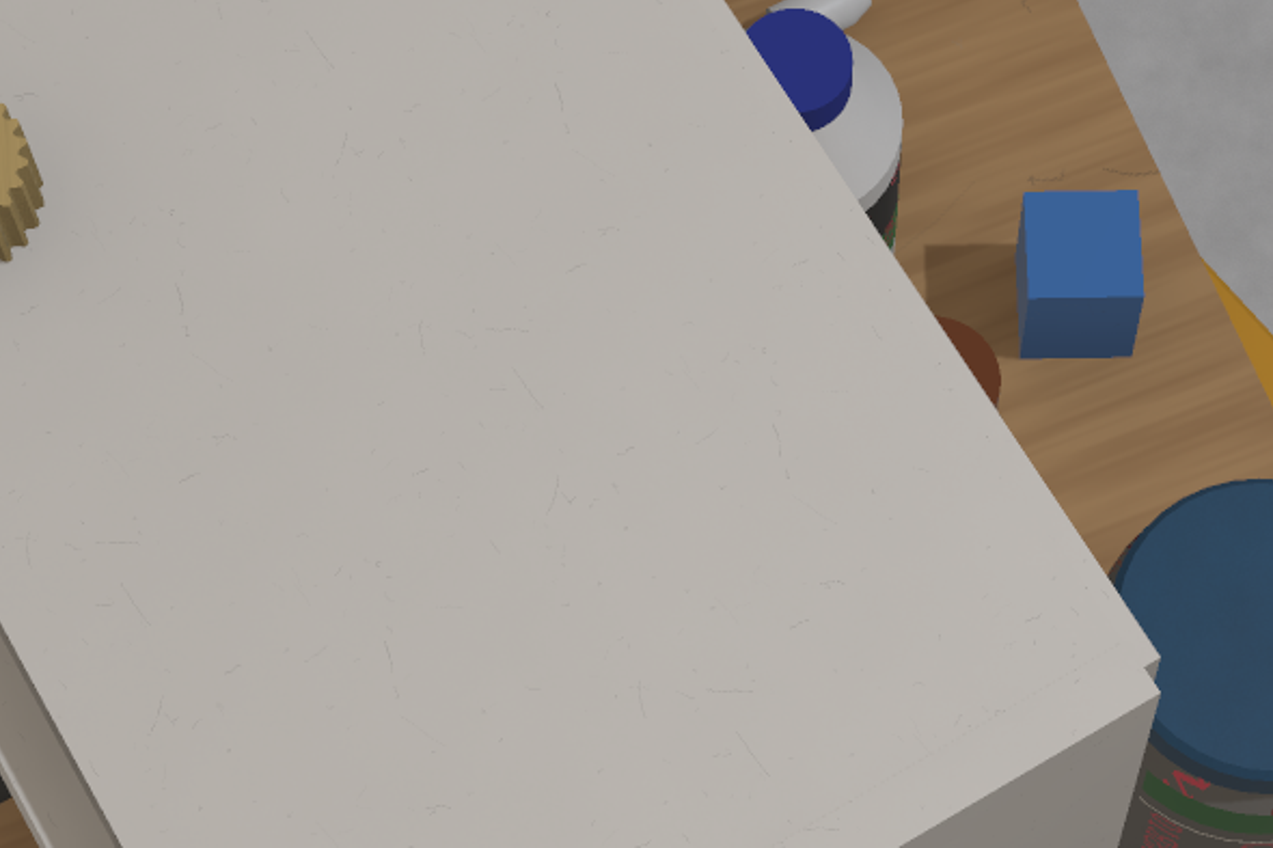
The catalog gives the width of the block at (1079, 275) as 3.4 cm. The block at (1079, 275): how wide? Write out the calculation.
Real size ≈ 3.4 cm (as stated)
Answer: 3.4 cm
